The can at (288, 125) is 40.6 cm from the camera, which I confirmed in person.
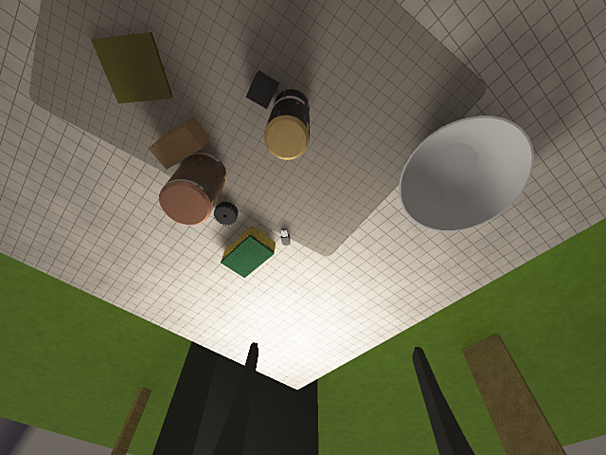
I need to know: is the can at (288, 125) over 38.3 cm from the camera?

Yes

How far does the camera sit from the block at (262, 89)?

Approximately 49.1 cm

